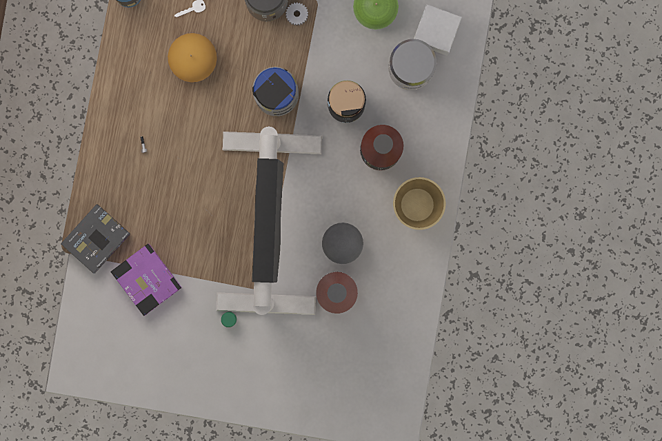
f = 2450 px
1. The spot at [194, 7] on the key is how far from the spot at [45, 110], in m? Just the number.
0.99
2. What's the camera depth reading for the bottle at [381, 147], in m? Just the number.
3.76
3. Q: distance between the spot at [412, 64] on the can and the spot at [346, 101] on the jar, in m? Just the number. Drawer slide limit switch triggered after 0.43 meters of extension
0.12
